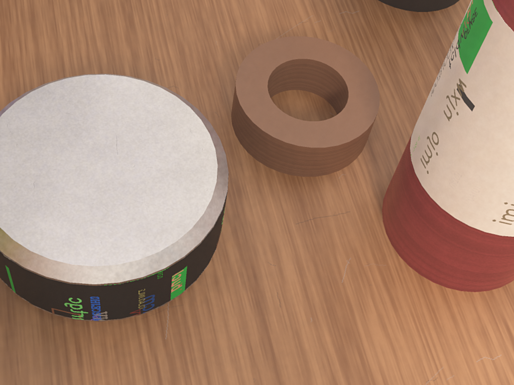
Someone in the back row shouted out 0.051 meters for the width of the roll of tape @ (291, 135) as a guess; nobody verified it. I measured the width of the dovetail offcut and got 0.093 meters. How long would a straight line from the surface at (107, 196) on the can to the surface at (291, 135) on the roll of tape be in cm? 7.8
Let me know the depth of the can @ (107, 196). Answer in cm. 26.1
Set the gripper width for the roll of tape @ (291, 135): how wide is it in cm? 5.5
